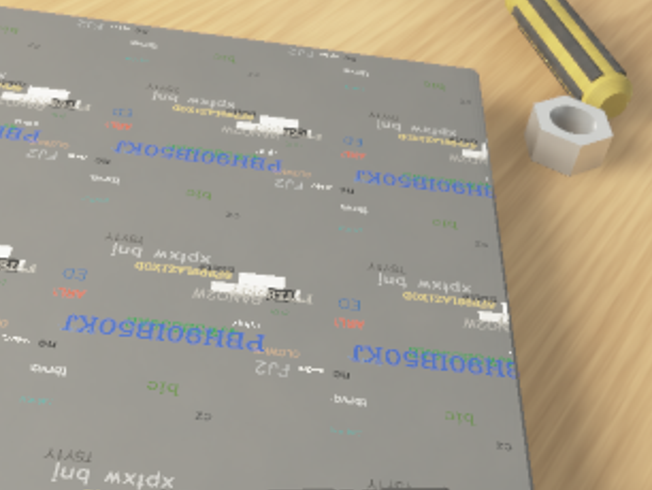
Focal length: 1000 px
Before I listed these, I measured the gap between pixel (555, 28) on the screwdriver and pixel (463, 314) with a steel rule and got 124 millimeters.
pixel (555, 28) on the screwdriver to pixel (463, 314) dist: 124 millimeters
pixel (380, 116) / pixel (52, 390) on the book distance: 110 millimeters
